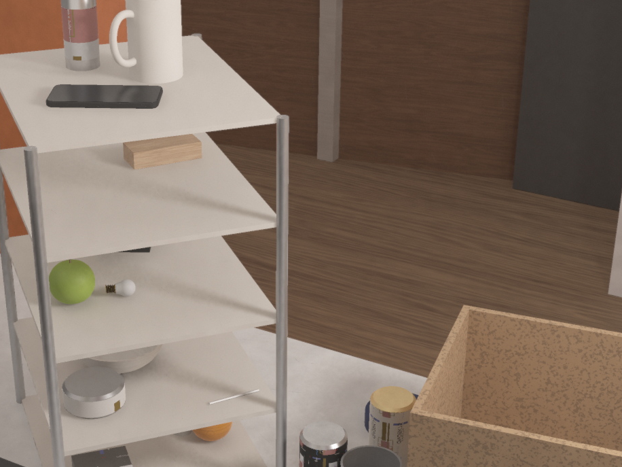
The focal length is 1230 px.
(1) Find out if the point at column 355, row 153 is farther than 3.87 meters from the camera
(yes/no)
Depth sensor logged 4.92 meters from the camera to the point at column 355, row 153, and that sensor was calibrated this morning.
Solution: Yes
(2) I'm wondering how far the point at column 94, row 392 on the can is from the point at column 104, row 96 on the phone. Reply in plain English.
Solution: Straight line: 0.4 meters.
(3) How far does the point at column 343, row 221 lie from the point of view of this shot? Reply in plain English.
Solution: 4.41 meters from the camera.
